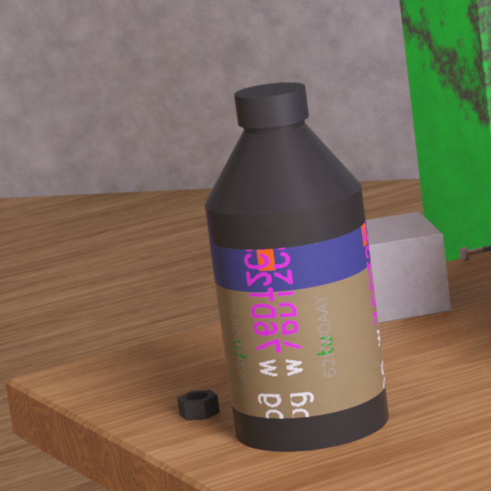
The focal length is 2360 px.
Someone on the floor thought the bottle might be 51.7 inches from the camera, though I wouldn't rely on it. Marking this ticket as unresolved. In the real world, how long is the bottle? Approx. 6.1 inches
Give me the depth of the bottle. Approx. 38.4 inches
